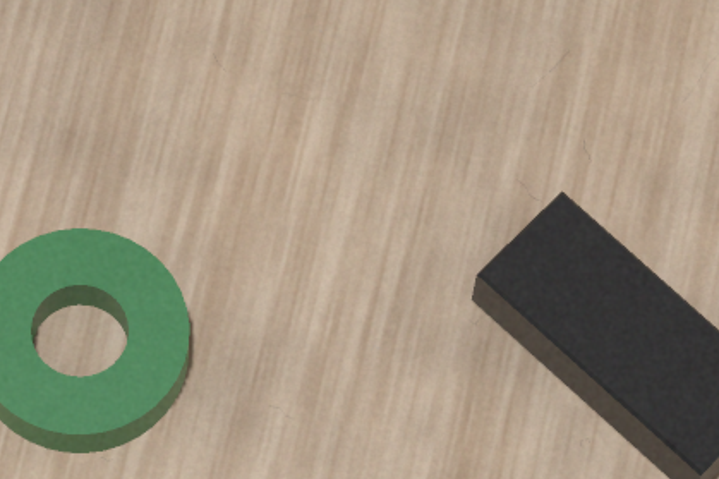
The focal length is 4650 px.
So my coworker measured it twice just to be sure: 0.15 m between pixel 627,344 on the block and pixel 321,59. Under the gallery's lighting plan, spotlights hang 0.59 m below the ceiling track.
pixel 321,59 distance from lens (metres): 1.57
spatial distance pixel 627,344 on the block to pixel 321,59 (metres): 0.15
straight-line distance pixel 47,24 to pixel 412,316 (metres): 0.16
